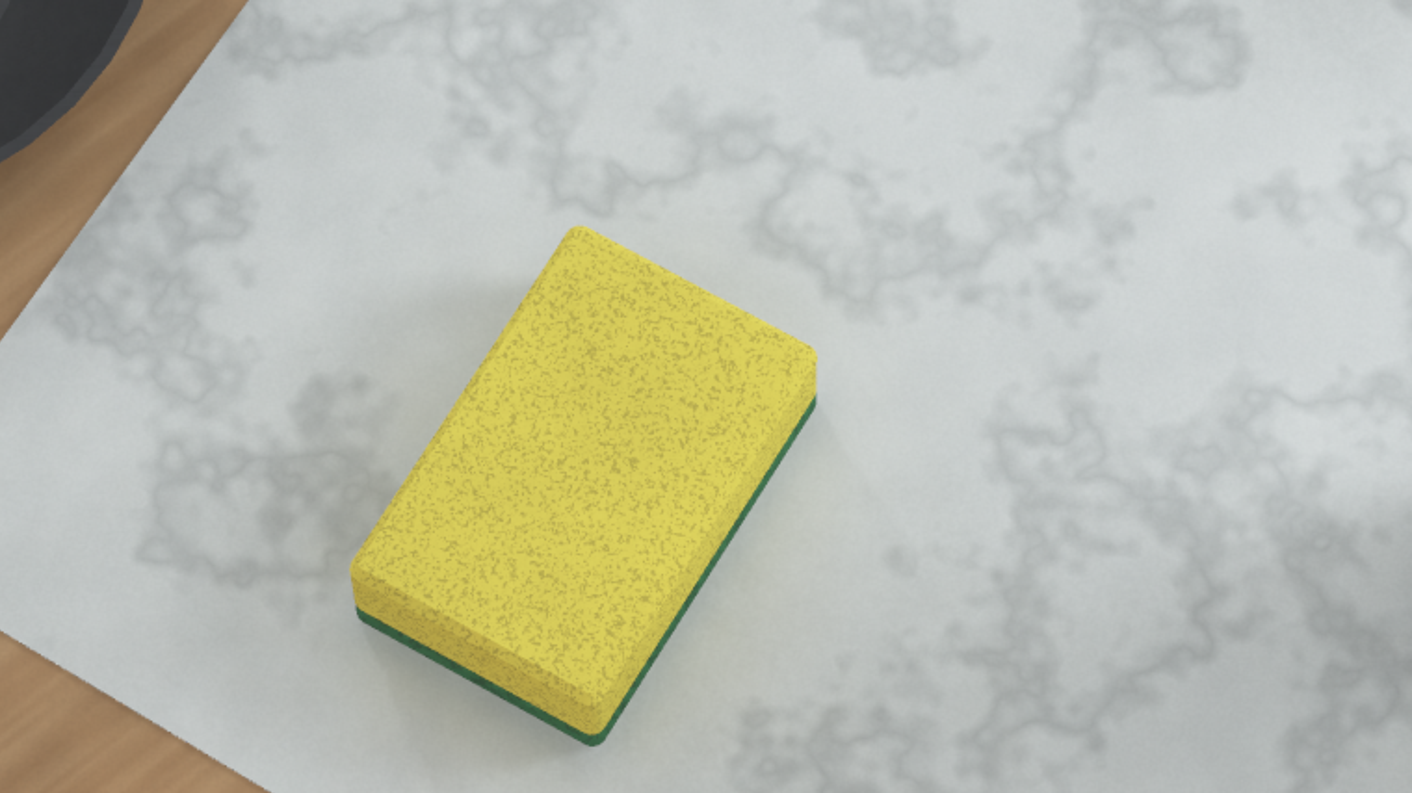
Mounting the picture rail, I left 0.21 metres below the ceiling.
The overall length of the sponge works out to 0.1 metres.
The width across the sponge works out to 0.06 metres.
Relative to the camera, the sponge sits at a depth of 1.32 metres.
